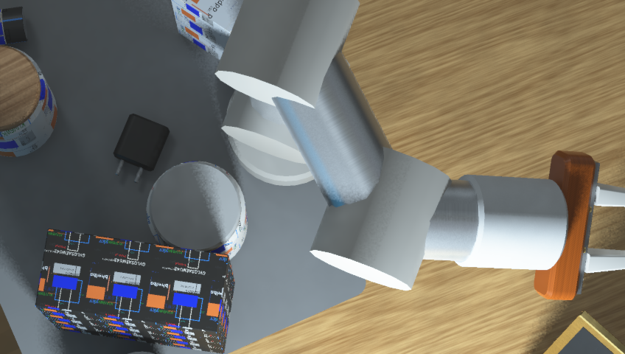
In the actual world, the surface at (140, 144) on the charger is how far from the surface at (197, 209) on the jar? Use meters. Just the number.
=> 0.13
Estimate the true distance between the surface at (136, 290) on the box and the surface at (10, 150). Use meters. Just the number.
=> 0.25
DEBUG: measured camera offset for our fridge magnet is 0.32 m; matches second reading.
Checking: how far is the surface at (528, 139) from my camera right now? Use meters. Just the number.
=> 2.28
